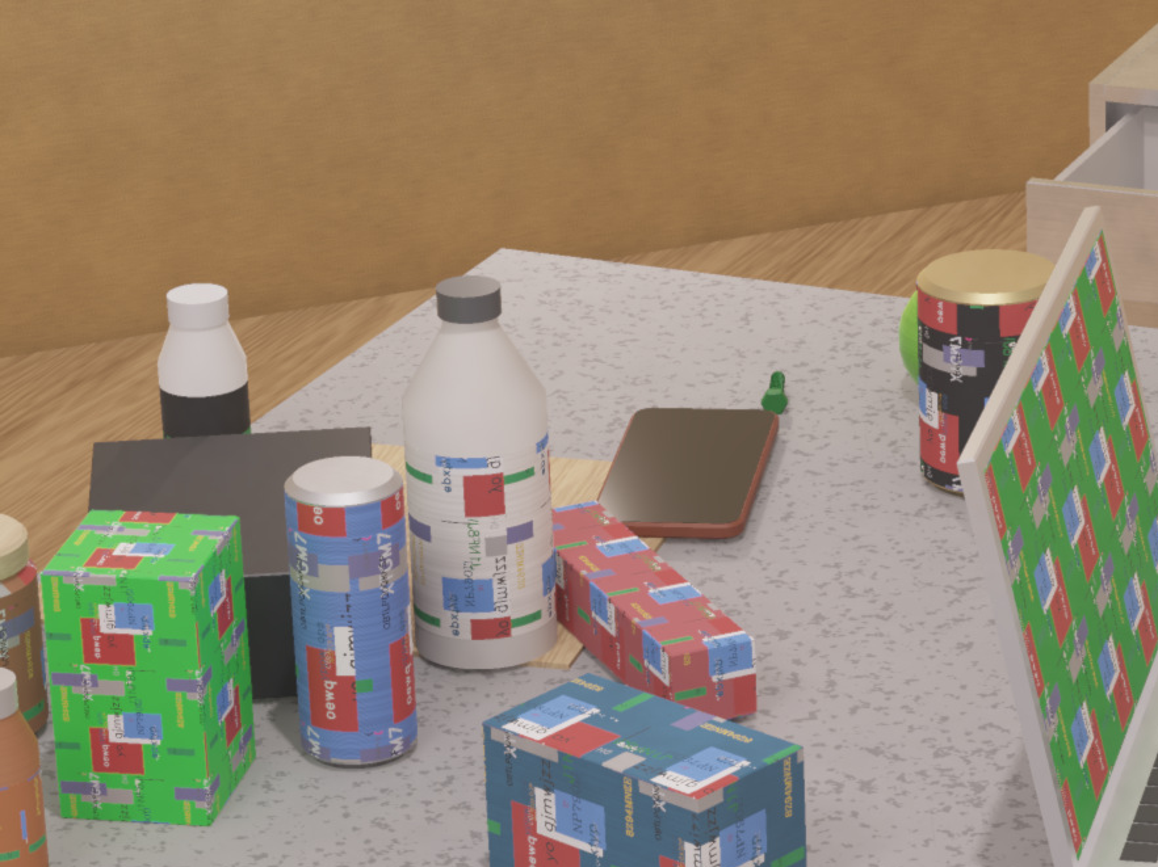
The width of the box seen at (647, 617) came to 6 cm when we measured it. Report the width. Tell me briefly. Measured across, the box seen at (647, 617) comes to 6 cm.
